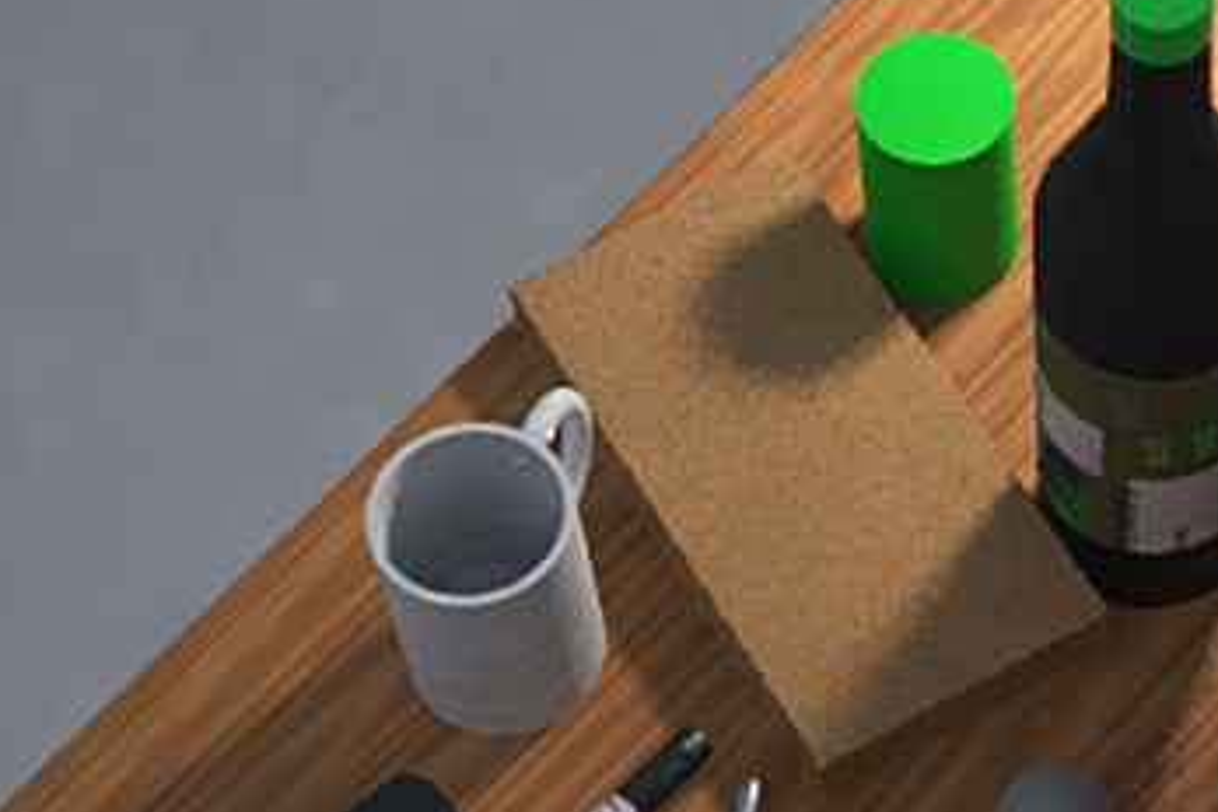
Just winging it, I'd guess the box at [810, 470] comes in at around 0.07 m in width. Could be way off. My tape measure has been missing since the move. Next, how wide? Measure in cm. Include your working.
Depth ~ 136.3 cm
Edge pixels: (670, 554), (943, 378)
Span in pixels = sqrt((943 - 670)**2 + (554 - 378)**2) = 325 px
Focal length ~ 3990 px
Actual span = depth * span in pixels / focal length = 136.3 * 325 / 3990 = 11.1 cm
